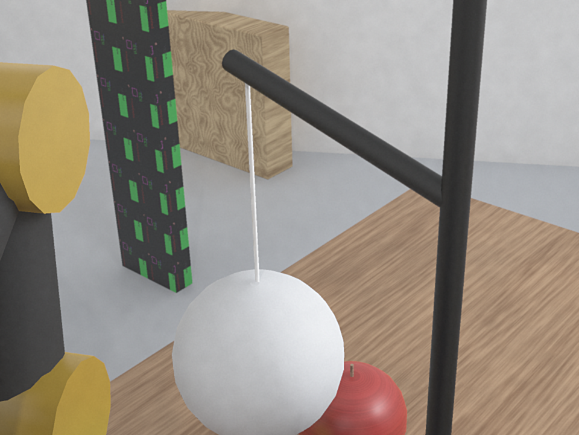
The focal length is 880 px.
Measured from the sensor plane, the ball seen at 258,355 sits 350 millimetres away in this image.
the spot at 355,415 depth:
699 millimetres.
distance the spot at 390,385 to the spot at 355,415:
45 millimetres.
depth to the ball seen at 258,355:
350 millimetres.
